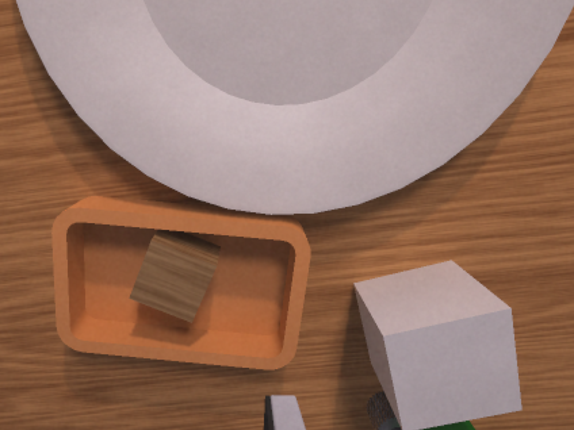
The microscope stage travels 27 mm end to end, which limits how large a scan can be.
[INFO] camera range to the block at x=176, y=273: 209 mm
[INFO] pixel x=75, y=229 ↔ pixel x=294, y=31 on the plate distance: 155 mm
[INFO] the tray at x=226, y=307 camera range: 249 mm
